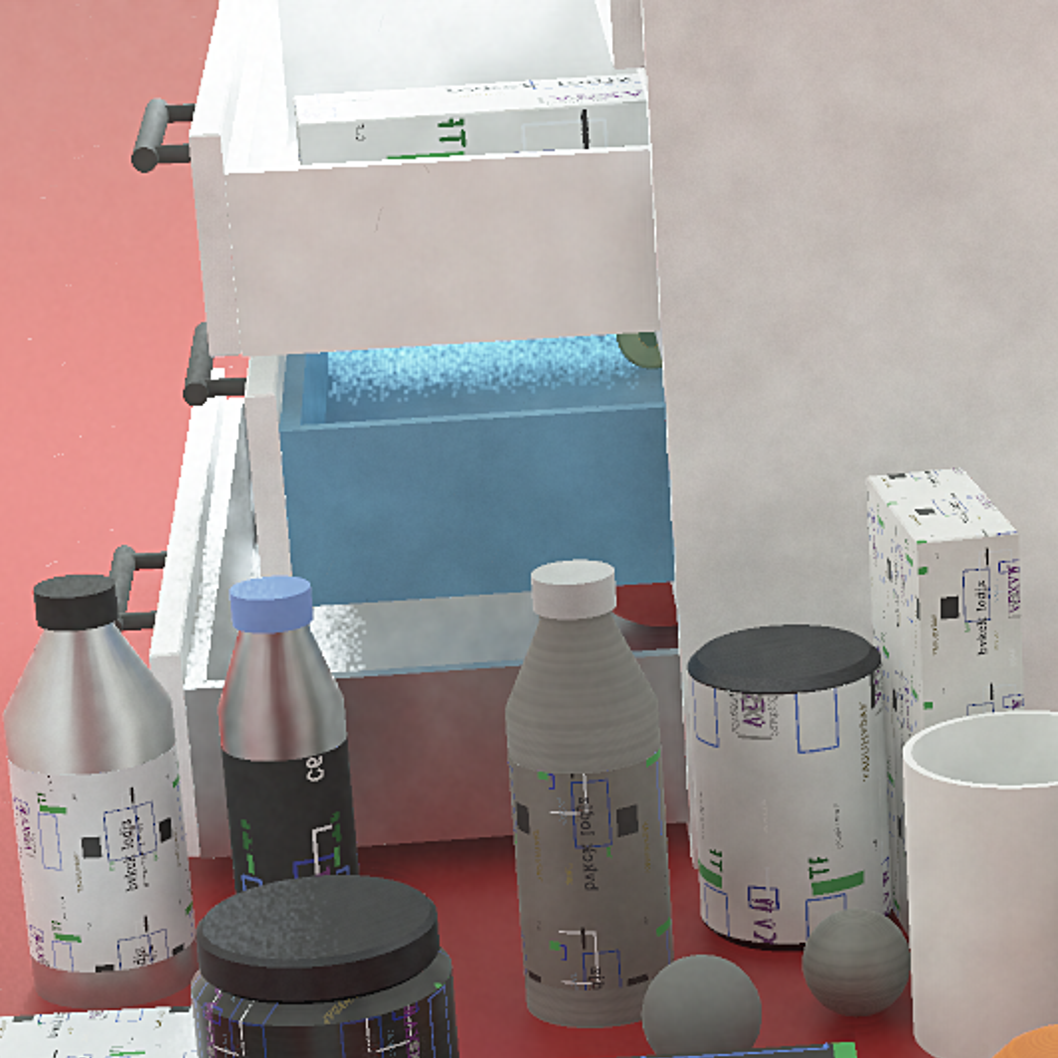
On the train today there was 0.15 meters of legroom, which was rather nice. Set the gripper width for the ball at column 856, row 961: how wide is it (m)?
The ball at column 856, row 961: about 0.04 meters.
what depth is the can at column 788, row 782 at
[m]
Depth: 1.59 meters.
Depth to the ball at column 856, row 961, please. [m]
Somewhere near 1.54 meters.
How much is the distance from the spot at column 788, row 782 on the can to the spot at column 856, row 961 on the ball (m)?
approx 0.09 meters
